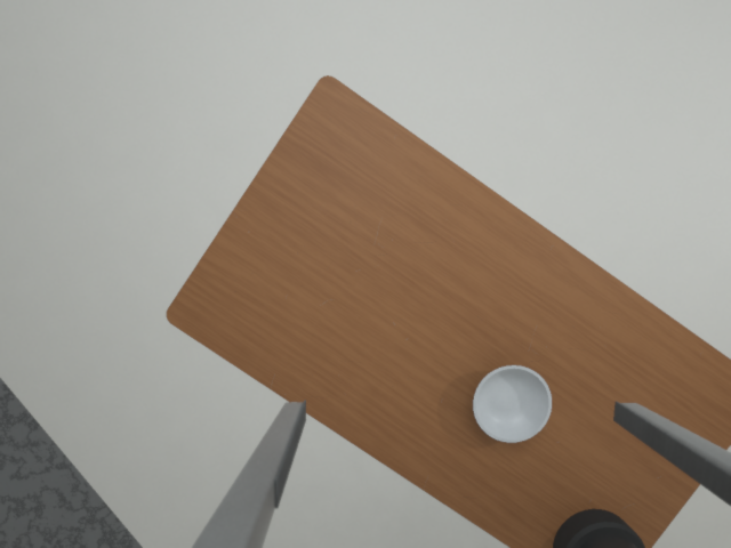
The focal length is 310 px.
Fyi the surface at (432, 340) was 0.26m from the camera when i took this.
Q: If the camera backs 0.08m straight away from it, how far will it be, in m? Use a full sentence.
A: That comes to 0.34m.
